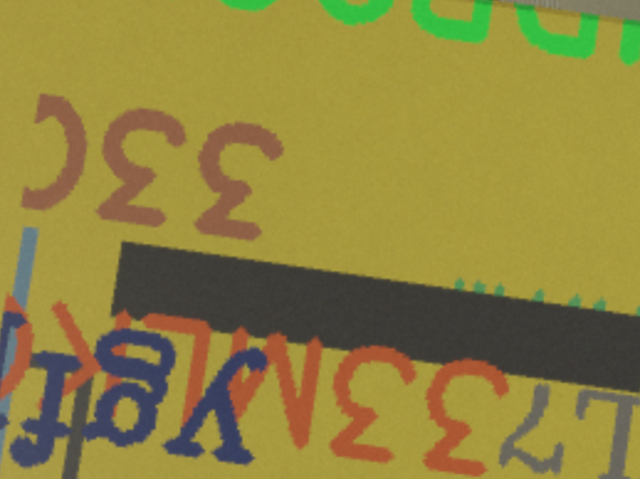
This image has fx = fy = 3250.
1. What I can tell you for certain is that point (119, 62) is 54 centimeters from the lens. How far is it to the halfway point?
Going by the figure you gave, it's 27 centimeters.
